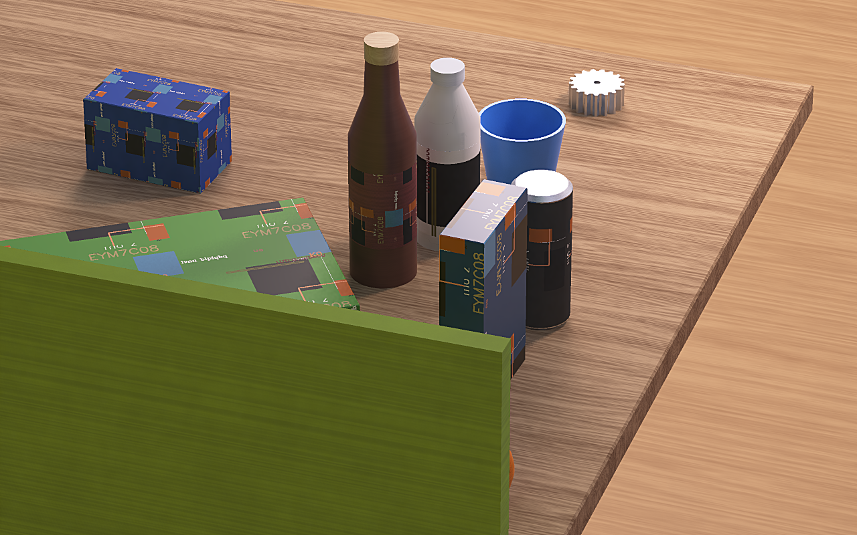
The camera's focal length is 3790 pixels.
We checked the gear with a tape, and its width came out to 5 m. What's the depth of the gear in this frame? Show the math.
5 m can't be right, so I'll go by the picture.
Physical size: about 5.2 cm
Edges: (569, 93), (624, 93)
Size in the image = 624 - 569 = 55 px
Distance from the camera = focal length * physical size / size in the image = 3790 * 5.2 / 55 = 358.3 cm
